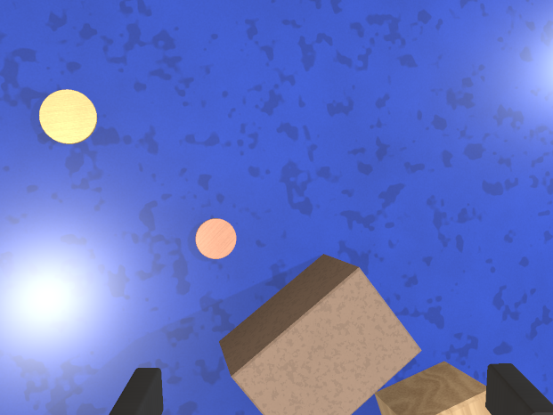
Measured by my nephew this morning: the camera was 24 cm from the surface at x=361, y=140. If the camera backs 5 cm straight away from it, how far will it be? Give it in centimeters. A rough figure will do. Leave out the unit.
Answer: 29
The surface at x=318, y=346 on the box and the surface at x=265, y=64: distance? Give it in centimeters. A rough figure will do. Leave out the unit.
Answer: 13
